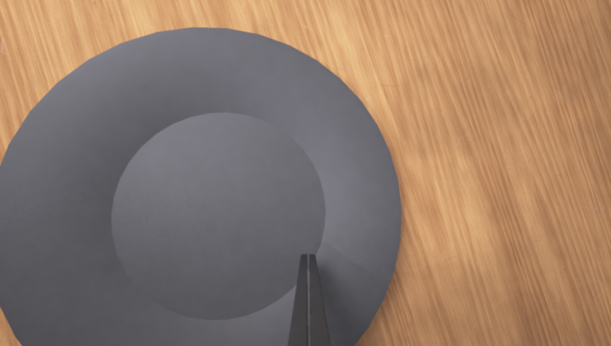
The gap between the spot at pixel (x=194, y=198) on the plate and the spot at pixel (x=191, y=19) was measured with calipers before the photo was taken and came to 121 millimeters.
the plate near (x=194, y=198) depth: 168 millimeters
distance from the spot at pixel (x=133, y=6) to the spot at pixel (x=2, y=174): 123 millimeters
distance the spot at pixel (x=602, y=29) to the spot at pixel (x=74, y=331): 482 millimeters
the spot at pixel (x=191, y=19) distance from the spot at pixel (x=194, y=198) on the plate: 121 millimeters
